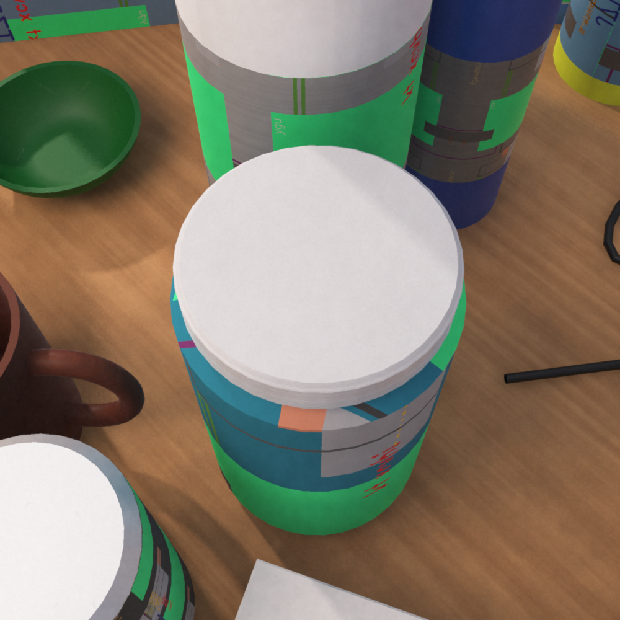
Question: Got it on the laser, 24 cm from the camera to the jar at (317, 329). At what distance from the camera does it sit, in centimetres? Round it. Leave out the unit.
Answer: 24

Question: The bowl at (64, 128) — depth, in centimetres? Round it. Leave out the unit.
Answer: 49

